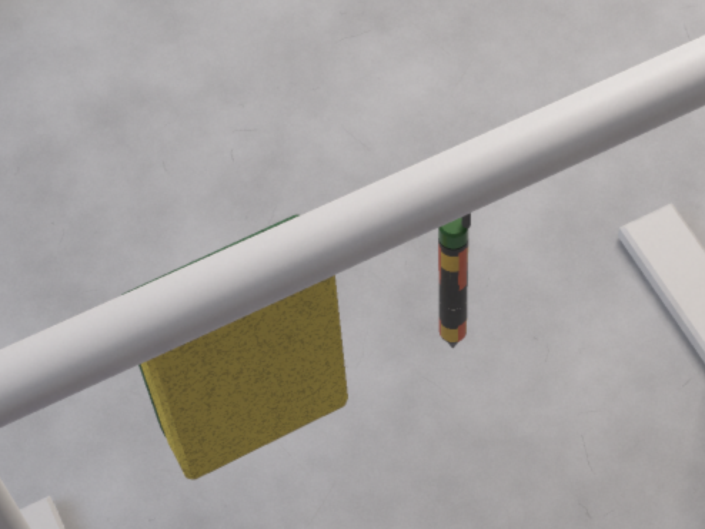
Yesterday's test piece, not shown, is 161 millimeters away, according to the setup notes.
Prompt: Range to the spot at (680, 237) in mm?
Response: Maybe 788 millimeters.

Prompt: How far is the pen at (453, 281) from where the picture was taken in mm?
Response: 566 millimeters from the camera.

